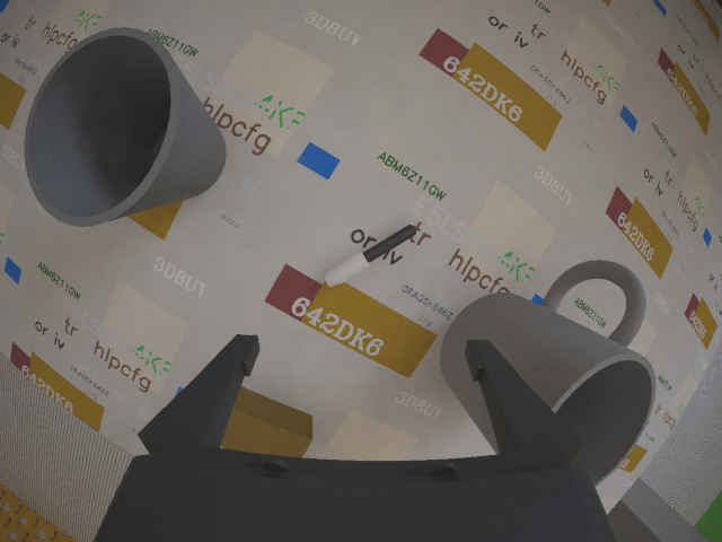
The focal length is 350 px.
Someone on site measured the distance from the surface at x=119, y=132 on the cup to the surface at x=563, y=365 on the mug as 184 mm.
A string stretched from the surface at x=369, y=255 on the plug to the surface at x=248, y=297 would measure 60 mm.
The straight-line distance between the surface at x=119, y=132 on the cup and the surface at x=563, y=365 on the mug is 184 mm.
